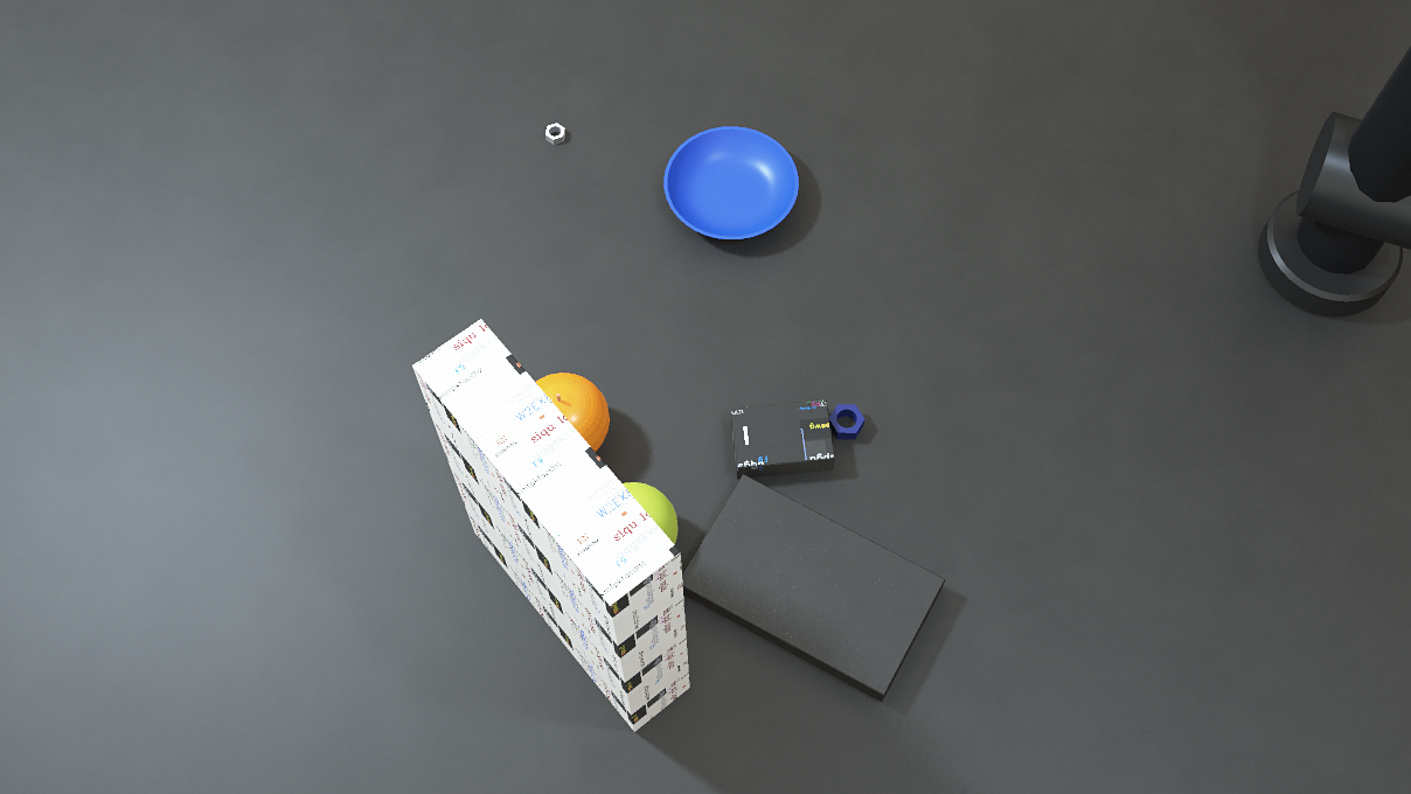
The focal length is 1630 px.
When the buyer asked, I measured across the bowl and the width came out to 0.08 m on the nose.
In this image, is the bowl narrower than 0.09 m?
yep

